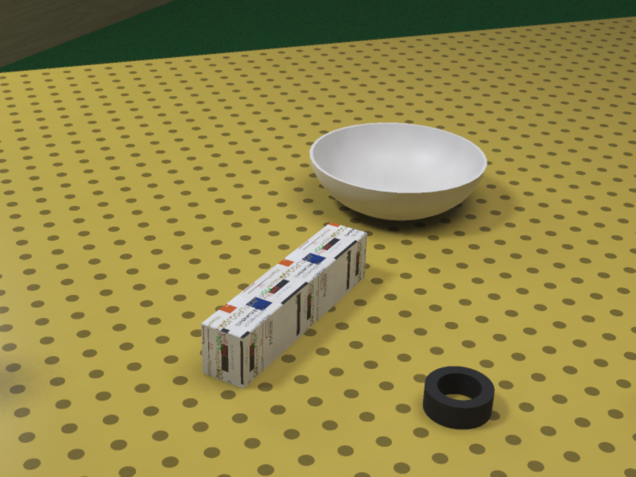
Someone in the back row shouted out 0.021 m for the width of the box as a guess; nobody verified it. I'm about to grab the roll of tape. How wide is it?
0.048 m.
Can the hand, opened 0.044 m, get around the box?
No.
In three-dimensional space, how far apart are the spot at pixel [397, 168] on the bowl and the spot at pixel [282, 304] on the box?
0.354 m.
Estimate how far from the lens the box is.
0.734 m.
